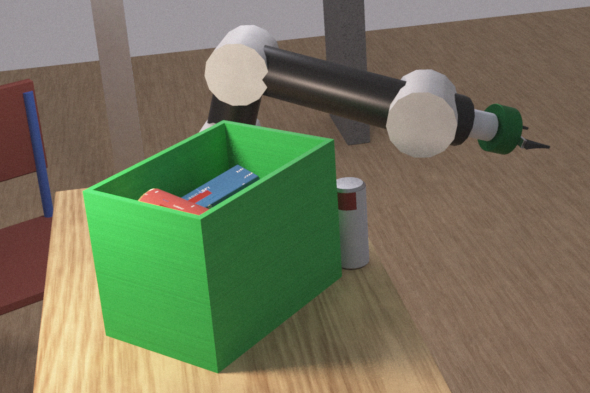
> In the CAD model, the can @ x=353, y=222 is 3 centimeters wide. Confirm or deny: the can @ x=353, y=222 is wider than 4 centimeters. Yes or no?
no
